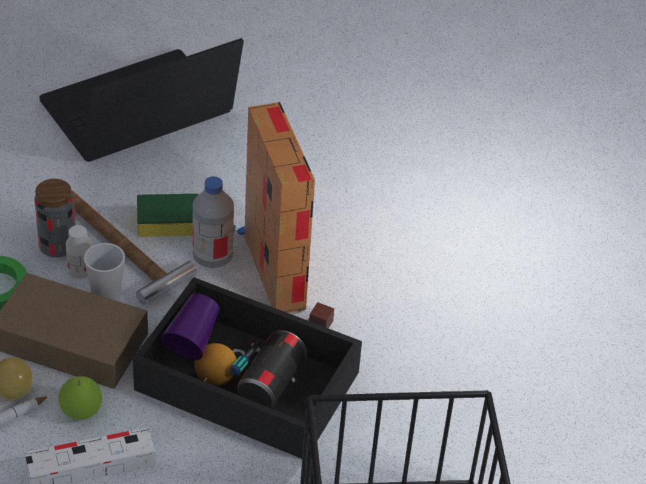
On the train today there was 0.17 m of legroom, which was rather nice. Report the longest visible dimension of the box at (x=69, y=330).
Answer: Approx. 0.23 m.
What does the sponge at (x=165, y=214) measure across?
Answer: Approx. 0.09 m.
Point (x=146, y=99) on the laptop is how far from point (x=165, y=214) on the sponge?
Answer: Approx. 0.23 m.
